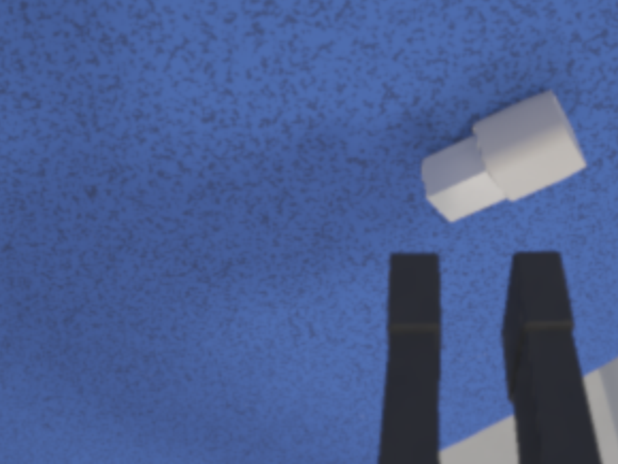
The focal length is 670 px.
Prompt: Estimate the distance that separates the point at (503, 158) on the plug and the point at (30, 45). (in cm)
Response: 10.3 centimetres

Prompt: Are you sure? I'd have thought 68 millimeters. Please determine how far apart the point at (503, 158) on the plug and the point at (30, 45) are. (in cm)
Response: 10.3 centimetres

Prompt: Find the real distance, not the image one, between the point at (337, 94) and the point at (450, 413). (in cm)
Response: 22.4 centimetres

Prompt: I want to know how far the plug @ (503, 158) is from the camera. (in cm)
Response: 13.8 centimetres

